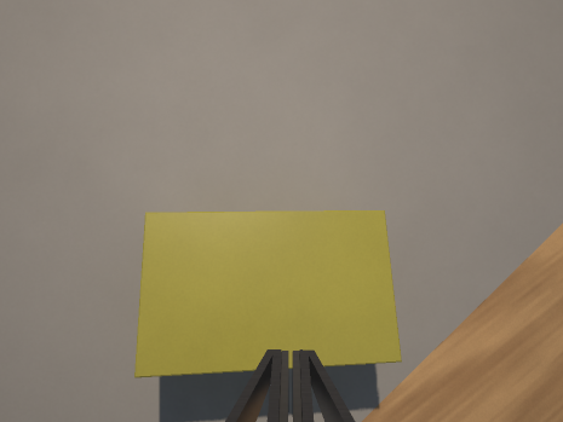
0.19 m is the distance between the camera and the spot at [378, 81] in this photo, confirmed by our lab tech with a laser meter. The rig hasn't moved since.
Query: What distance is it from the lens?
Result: 0.19 m
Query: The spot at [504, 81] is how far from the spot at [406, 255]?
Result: Approx. 0.111 m
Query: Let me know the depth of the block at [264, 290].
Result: Approx. 0.124 m
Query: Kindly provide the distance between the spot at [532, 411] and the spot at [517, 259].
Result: Approx. 0.062 m
